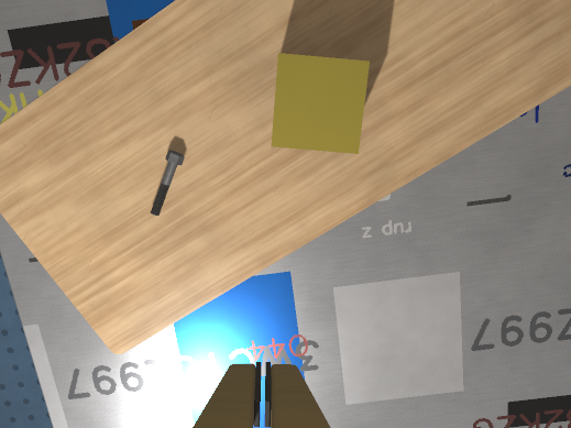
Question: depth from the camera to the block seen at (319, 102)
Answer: Its depth is about 0.344 m.

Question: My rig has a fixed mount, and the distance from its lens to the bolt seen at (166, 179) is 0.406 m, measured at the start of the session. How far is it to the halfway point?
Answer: Going by the figure you gave, it's 0.203 m.

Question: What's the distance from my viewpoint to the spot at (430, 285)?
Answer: 0.44 m.

